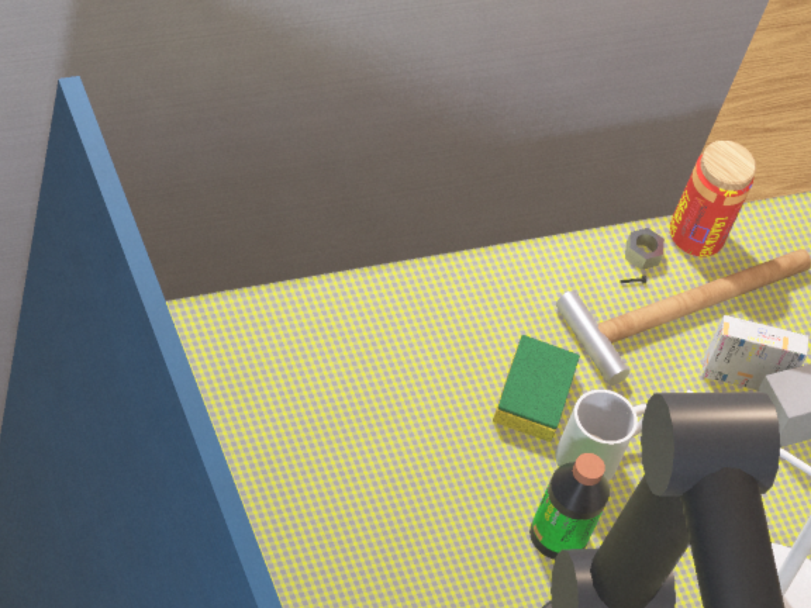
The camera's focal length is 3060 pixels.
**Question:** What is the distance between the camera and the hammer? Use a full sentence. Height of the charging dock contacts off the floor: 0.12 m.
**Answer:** The scene depth at the hammer is 3.32 m.

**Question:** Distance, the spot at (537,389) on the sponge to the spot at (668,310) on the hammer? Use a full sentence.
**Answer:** Between the spot at (537,389) on the sponge and the spot at (668,310) on the hammer, the distance is 0.2 m.

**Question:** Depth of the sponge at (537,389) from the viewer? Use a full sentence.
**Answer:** The depth of the sponge at (537,389) is 3.2 m.

